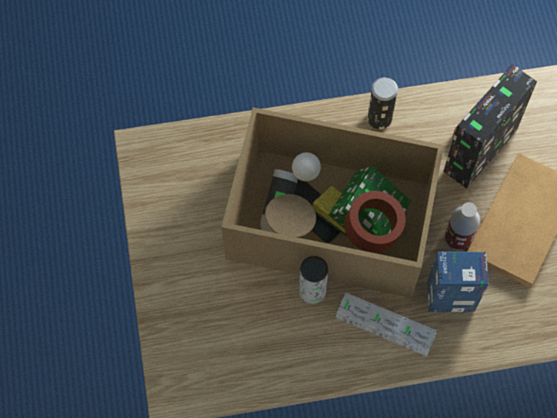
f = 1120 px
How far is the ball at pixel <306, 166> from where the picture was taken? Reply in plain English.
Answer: The distance from the camera to the ball at pixel <306, 166> is 2.2 m.
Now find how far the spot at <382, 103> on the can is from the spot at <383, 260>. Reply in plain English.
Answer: Measured in 3D, the distance from the spot at <382, 103> on the can to the spot at <383, 260> is 0.36 m.
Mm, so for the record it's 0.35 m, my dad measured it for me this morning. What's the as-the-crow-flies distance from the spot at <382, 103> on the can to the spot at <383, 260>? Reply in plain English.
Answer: A straight line from the spot at <382, 103> on the can to the spot at <383, 260> would be 0.35 m long.
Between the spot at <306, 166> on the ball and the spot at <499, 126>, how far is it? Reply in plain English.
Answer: The vector from the spot at <306, 166> on the ball to the spot at <499, 126> has a length of 0.37 m.
